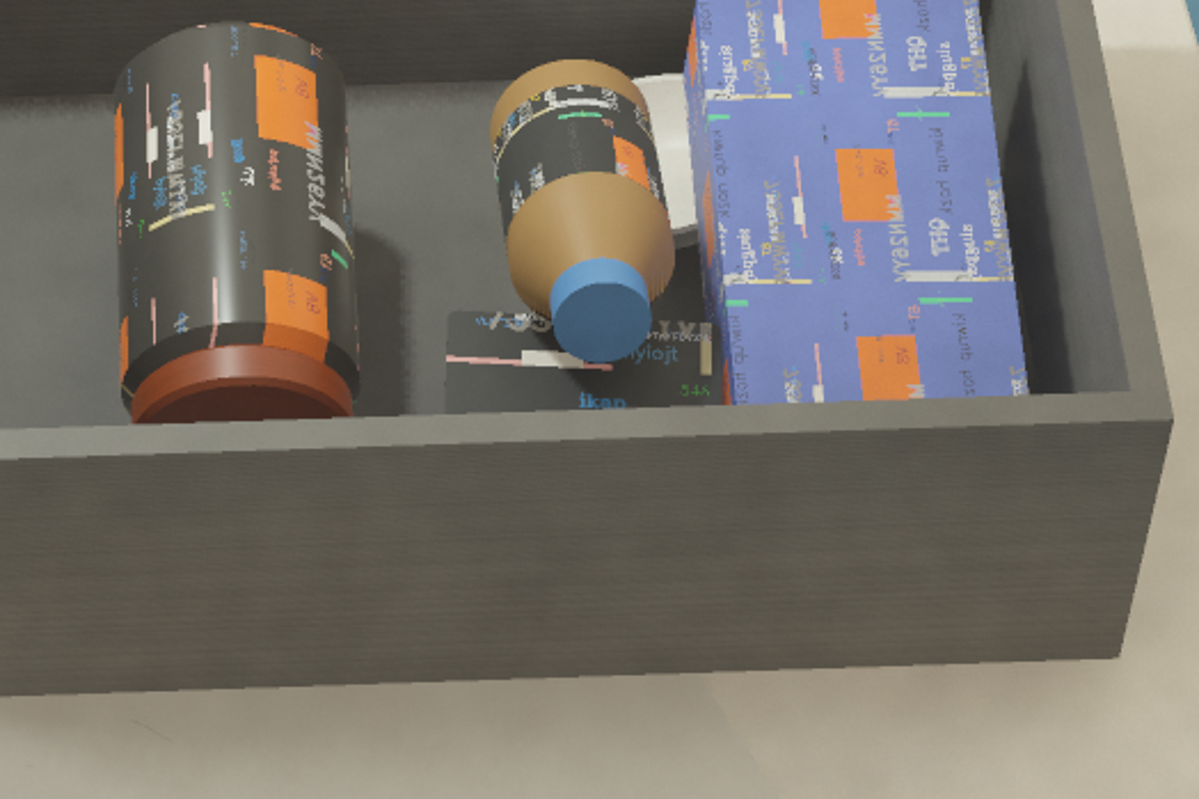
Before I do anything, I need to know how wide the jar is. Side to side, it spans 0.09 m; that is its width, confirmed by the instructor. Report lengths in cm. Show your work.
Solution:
Physical size = 9.0 cm (from the question)
So the width is 9.0 cm.
